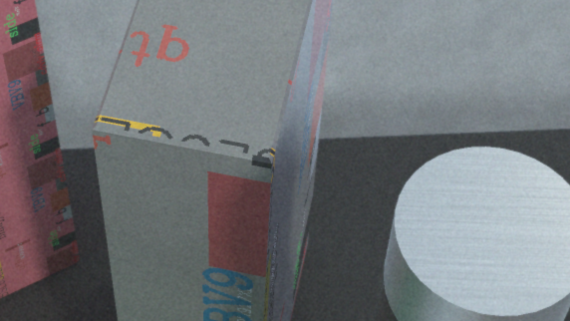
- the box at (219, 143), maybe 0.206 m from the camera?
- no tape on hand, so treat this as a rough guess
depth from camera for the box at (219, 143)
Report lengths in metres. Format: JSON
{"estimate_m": 0.271}
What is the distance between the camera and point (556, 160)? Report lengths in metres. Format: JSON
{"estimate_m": 0.495}
